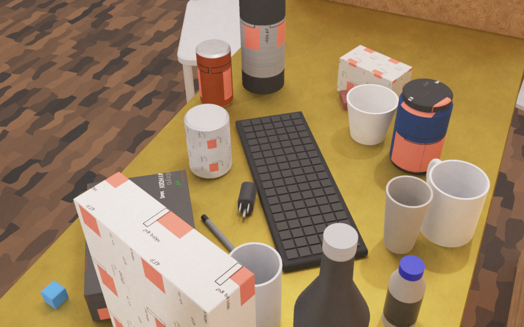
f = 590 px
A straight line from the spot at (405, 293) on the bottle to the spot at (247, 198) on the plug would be 0.301 m long.
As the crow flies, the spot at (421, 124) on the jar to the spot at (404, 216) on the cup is 0.192 m.
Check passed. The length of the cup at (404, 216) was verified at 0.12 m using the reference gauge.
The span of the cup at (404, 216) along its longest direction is 0.12 m.
